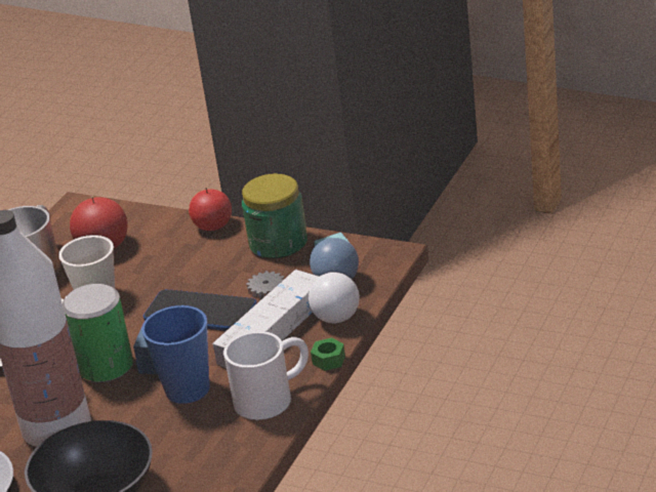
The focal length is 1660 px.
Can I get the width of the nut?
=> 0.04 meters
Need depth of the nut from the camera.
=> 2.1 meters
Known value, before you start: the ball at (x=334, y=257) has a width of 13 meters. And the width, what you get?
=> It looks closer to 0.06 meters, so I'd double-check that 13 meters.
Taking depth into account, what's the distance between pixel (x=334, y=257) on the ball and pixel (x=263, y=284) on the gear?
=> 0.11 meters
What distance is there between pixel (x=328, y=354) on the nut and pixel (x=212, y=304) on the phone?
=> 0.22 meters
